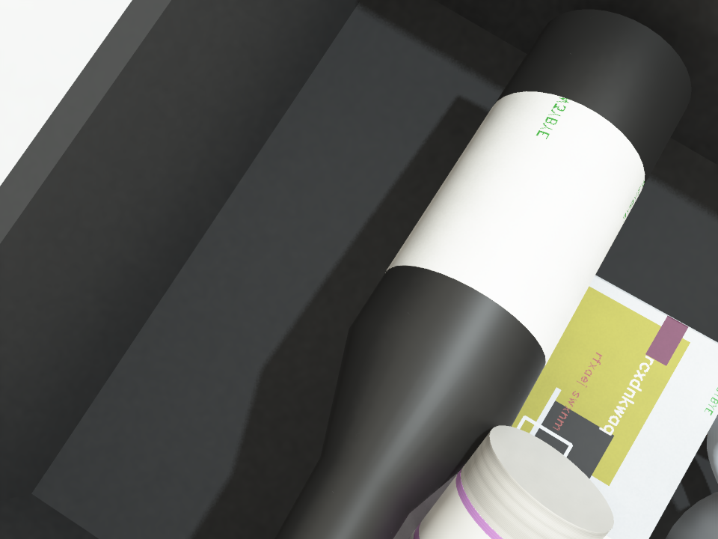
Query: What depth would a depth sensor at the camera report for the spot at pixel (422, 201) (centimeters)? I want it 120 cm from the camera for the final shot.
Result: About 40.7 cm.
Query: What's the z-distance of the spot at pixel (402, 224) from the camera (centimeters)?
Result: About 40.5 cm.
